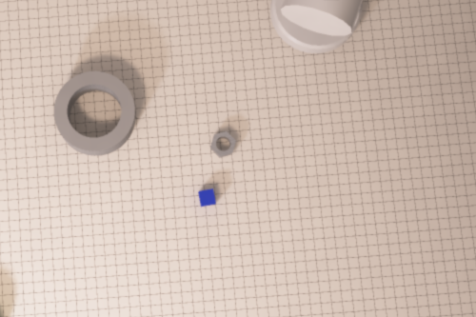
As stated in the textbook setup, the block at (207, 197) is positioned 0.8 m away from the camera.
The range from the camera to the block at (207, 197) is 0.8 m.
